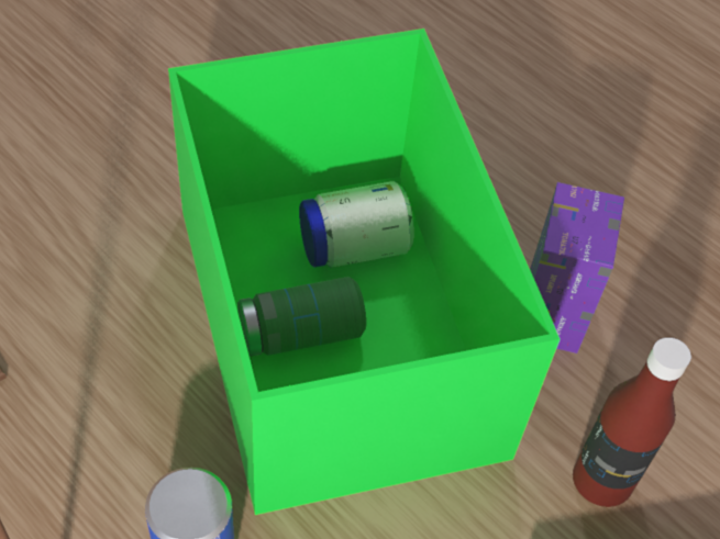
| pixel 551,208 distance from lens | 1143 millimeters |
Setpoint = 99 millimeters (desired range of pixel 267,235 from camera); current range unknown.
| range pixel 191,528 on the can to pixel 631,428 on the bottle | 385 millimeters |
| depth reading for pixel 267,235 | 1277 millimeters |
